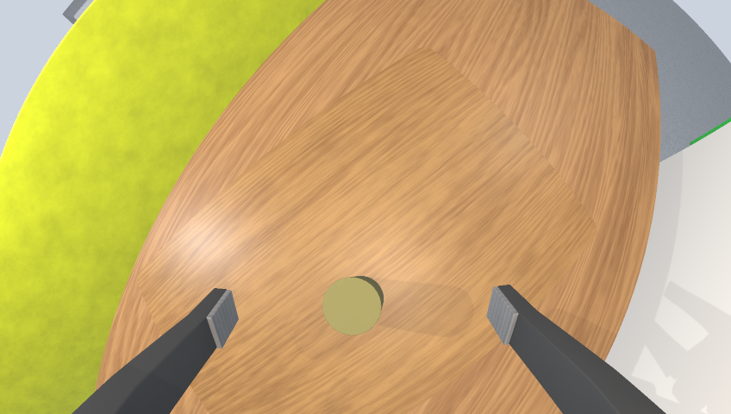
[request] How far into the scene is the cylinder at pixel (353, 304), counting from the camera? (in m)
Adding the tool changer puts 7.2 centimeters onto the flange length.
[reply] About 0.177 m from the camera.
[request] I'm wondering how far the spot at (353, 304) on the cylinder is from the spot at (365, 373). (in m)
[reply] 0.089 m or so.
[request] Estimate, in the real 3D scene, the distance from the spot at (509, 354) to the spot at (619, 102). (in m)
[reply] Close to 0.339 m.
